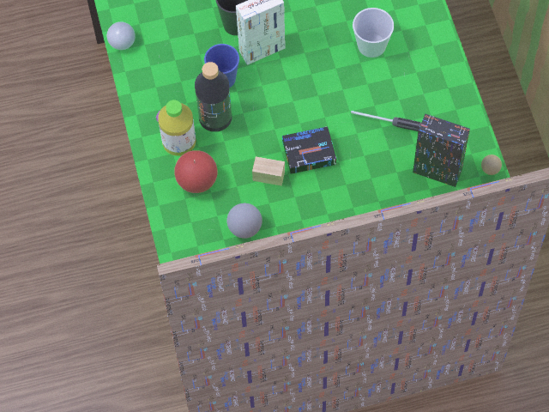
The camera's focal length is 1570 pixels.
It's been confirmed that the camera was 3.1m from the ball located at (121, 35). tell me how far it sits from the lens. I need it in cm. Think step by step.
Distance from the camera = 310.0 cm, as given
There's nothing to calculate: the depth is 310.0 cm.
